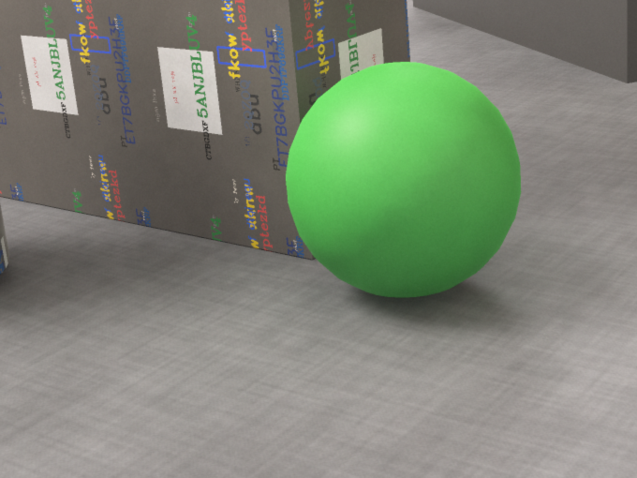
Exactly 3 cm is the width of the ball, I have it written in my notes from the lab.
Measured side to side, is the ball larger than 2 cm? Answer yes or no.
Yes.
